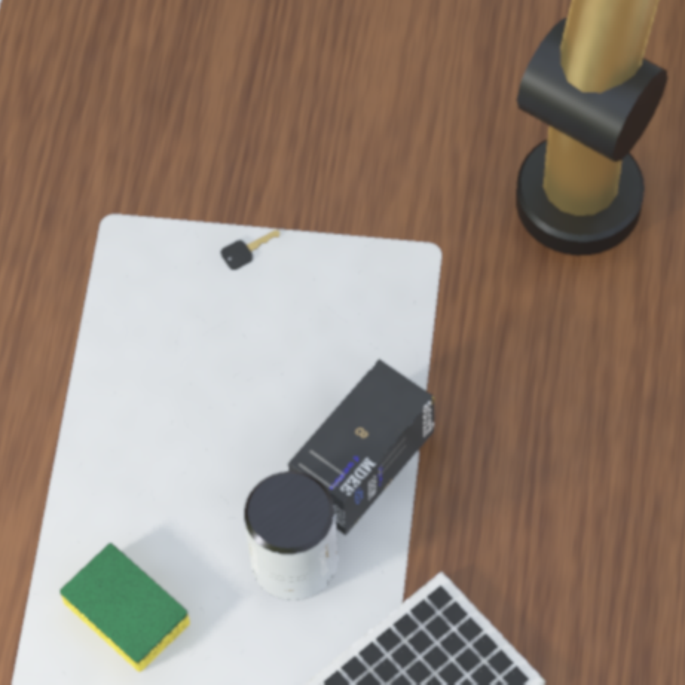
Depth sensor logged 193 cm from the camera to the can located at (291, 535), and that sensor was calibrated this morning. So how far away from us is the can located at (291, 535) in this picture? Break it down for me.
Depth = 193.0 cm (given)
No estimate is needed, so the answer is 193.0 cm.
